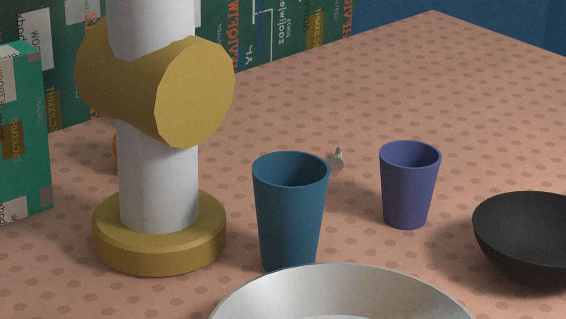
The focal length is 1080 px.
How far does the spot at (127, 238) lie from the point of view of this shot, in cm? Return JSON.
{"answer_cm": 106.1}
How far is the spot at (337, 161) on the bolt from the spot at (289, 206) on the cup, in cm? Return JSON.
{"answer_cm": 25.1}
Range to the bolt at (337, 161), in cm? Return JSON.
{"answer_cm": 126}
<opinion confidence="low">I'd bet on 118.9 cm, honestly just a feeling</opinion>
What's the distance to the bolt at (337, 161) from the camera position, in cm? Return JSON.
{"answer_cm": 126}
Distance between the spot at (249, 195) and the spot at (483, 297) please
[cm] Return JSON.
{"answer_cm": 30}
